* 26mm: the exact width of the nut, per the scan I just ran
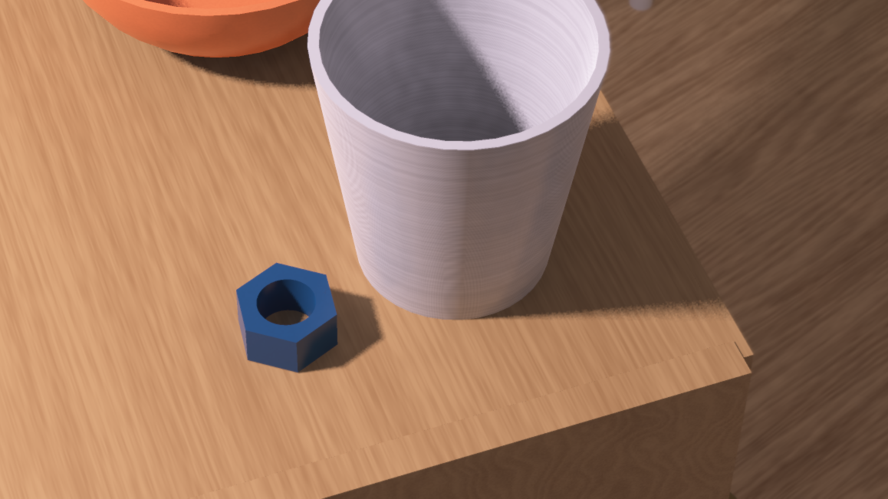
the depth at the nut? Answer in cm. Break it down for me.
Physical size = 2.6 cm (from the question)
Edge pixels: (240, 328), (334, 306)
Size in pixels = √((334 - 240)² + (328 - 306)²) = 97 px
Focal length ≈ 2400 px
Distance = focal length × physical size / size in pixels = 2400 × 2.6 / 97 = 64.3 cm
